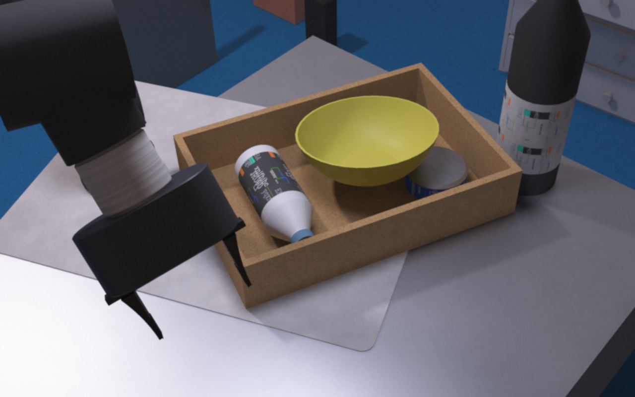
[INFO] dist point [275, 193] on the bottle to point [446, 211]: 8 inches.
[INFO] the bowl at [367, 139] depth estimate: 46 inches.
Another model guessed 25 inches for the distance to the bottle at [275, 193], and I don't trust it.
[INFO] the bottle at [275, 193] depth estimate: 41 inches.
